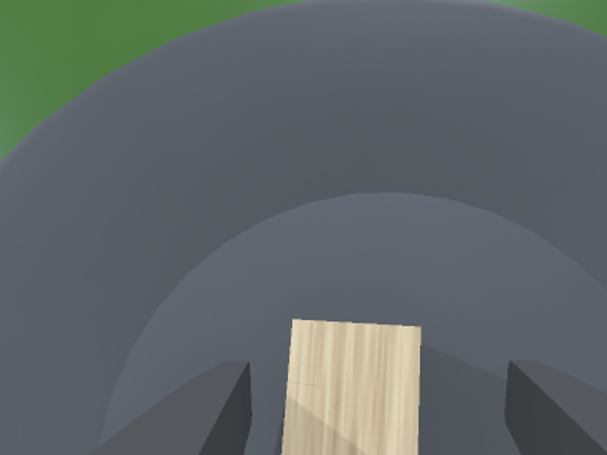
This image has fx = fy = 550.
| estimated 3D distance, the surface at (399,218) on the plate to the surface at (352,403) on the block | 59 mm |
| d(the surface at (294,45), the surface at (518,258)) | 90 mm |
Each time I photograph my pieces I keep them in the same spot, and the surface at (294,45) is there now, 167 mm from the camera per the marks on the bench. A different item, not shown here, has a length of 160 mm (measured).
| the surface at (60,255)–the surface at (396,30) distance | 115 mm |
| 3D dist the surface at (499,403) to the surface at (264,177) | 91 mm |
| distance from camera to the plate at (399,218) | 160 mm |
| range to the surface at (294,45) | 167 mm |
